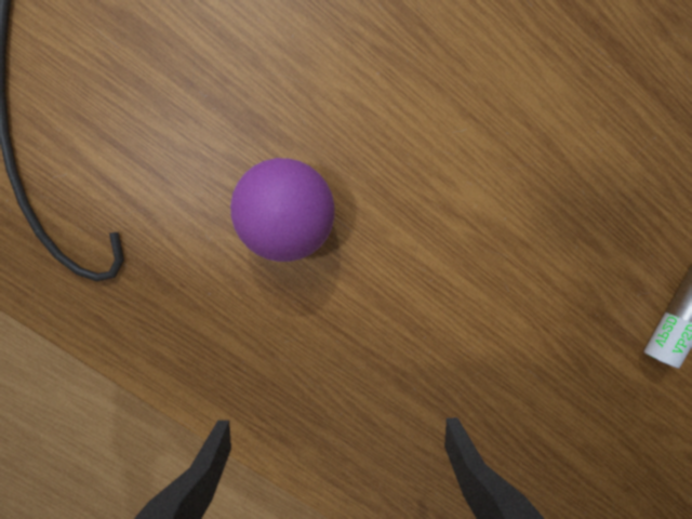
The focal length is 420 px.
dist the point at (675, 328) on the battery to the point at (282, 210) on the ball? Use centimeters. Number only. 26.5
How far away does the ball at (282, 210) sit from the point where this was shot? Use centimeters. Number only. 20.2
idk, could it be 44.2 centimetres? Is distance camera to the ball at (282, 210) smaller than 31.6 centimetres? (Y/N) Y.
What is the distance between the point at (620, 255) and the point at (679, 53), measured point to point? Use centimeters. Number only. 12.8
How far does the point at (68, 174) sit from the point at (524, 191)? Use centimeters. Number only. 28
